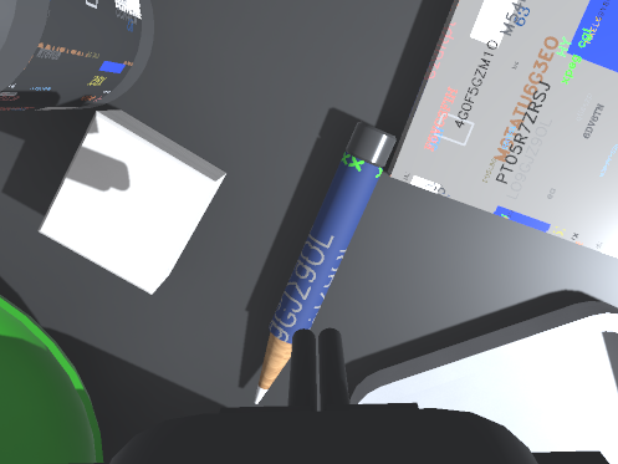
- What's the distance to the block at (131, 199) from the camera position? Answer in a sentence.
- It's 19.7 centimeters away.
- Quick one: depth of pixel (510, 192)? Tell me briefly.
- Around 20.9 centimeters.
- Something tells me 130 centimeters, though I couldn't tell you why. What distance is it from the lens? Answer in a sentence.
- It's roughly 20.9 centimeters from the lens.
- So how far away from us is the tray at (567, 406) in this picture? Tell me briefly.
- Around 23.8 centimeters.
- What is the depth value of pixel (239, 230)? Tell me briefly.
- 22.6 centimeters or so.
